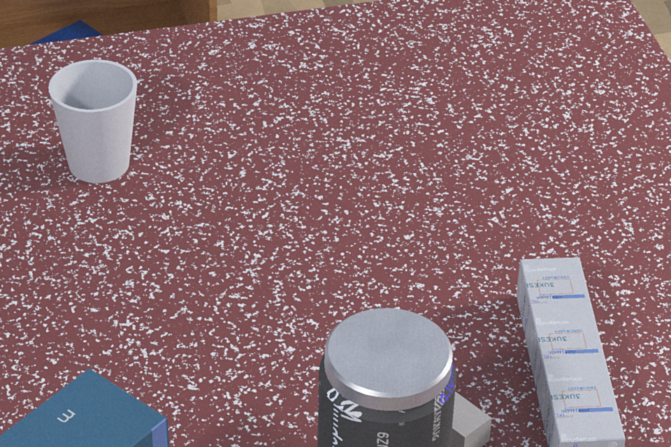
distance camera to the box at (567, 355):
133.4 cm.
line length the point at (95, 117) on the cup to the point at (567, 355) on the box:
40.3 cm.
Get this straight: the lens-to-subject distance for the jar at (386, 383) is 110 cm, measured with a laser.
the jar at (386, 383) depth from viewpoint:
110 cm.
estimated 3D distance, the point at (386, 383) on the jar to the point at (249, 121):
46.5 cm.
